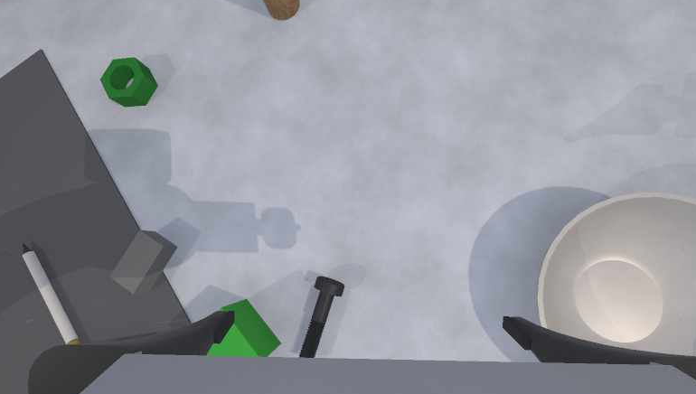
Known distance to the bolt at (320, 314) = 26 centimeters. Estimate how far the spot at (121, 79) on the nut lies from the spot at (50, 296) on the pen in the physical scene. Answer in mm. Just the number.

205

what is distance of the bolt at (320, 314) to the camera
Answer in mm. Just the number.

260

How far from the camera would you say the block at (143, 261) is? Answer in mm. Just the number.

275

